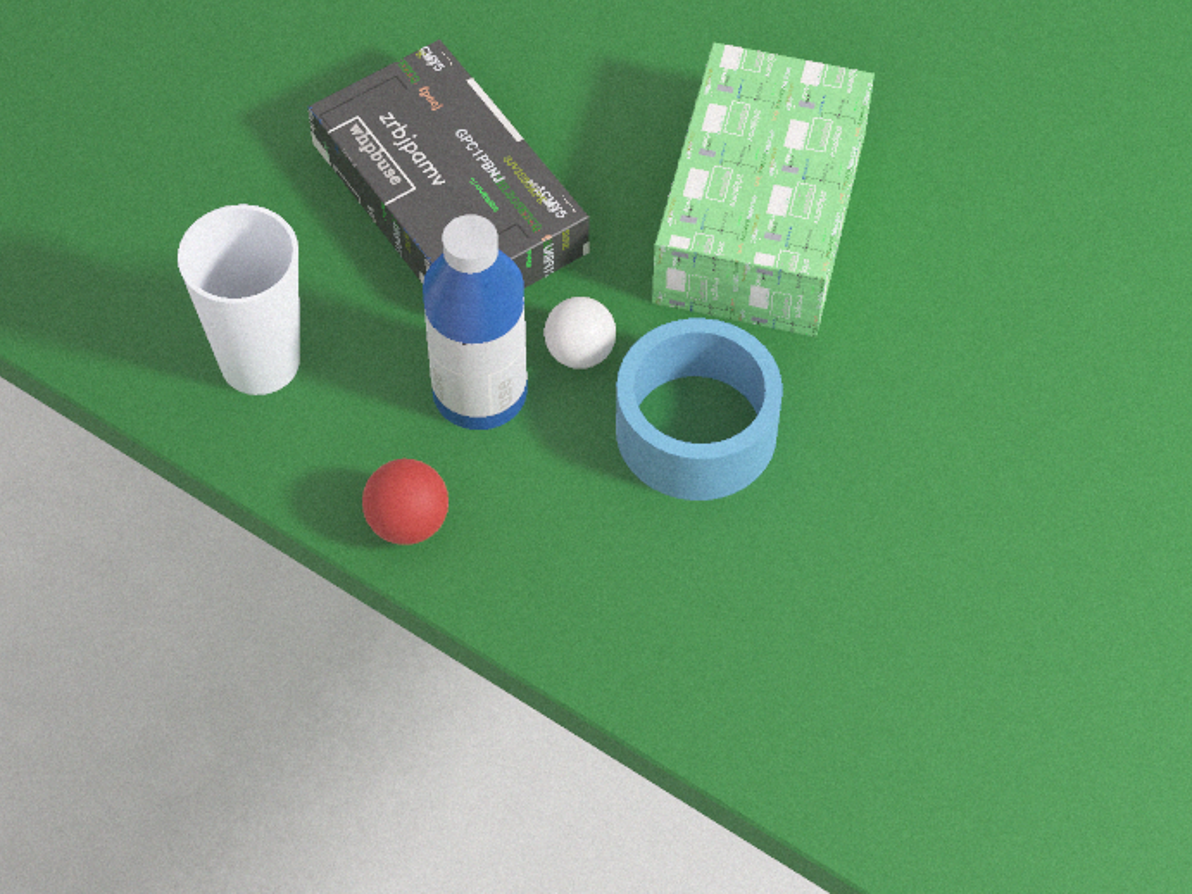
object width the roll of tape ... 0.3ft
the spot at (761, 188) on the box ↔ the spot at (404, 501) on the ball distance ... 1ft
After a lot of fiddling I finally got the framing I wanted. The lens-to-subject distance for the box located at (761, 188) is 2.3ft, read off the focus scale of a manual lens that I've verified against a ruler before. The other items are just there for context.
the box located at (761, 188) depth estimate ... 2.3ft
